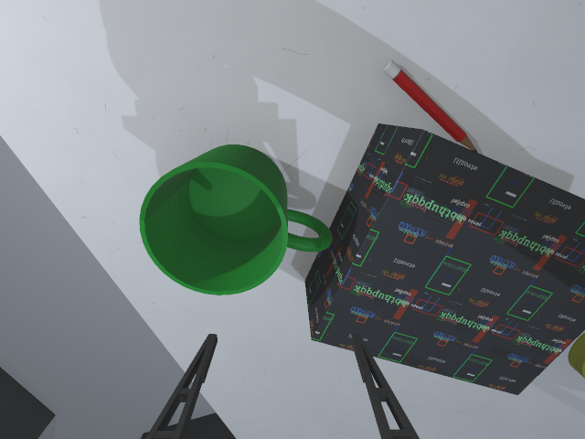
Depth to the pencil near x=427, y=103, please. Approximately 207 mm
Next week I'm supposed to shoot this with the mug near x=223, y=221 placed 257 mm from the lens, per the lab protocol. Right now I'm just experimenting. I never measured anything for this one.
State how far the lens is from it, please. Approximately 245 mm
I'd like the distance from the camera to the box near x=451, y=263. Approximately 180 mm
